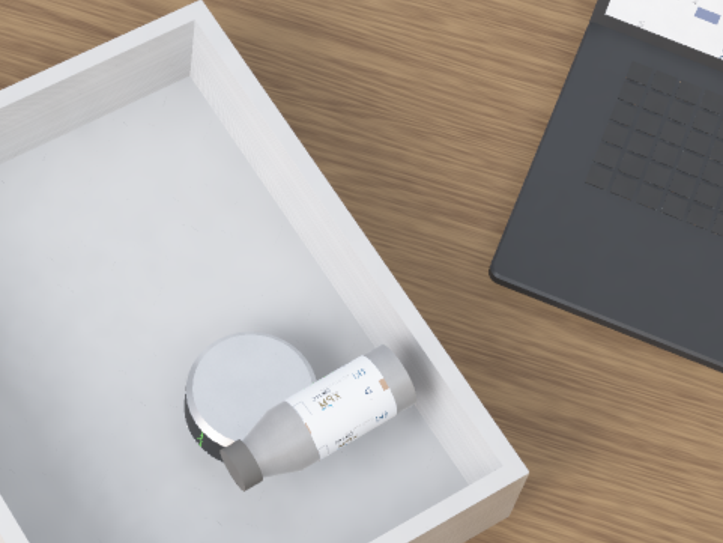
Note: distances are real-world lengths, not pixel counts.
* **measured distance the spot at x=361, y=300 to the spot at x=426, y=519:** 0.18 m
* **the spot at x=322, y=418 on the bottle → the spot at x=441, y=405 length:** 0.09 m
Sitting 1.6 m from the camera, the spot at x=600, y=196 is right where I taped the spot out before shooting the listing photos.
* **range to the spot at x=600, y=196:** 1.6 m
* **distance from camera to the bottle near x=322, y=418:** 1.42 m
